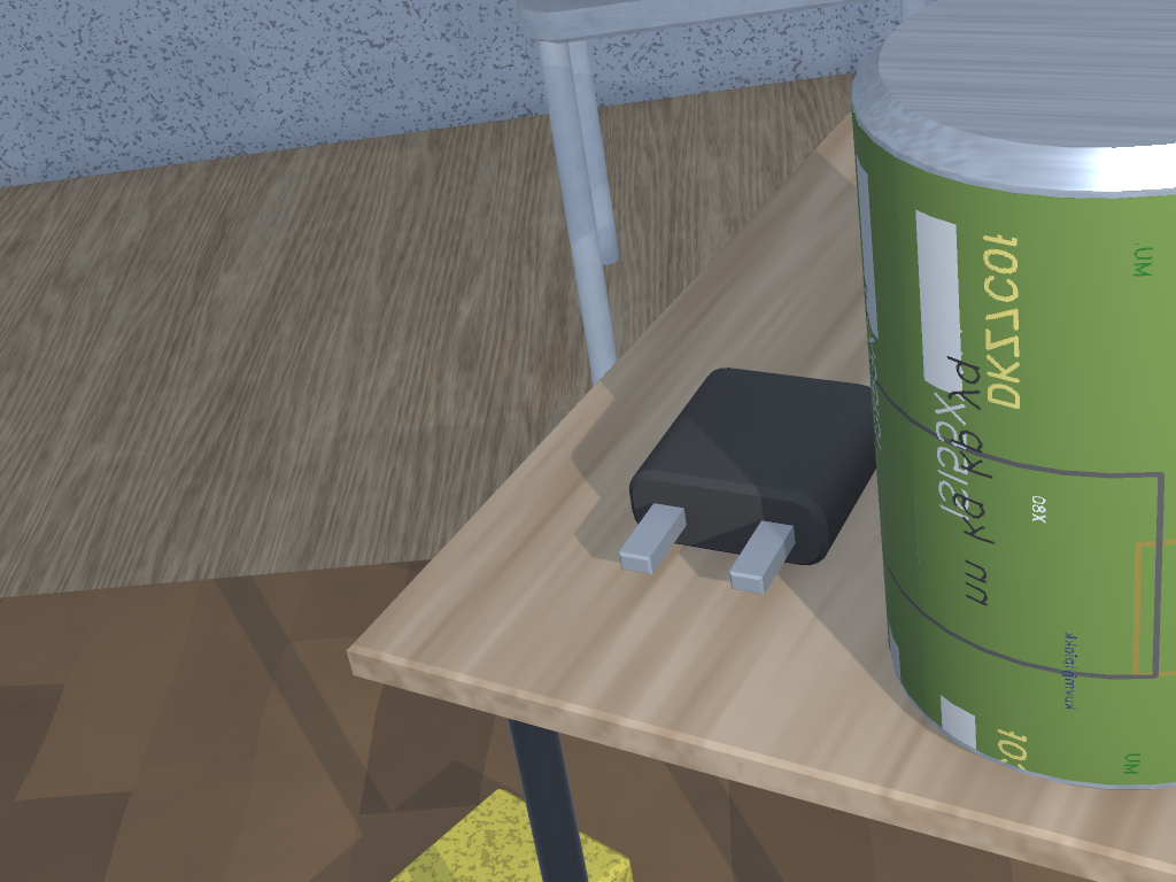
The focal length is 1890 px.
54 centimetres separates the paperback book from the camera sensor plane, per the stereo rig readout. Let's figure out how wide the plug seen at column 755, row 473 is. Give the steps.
Distance from the camera ≈ 35.8 cm
Edges: (643, 463), (859, 496)
Size in the image = √((859 - 643)² + (496 - 463)²) = 219 px
Physical size = distance from the camera × size in the image / focal length = 35.8 × 219 / 1890 = 4.1 cm
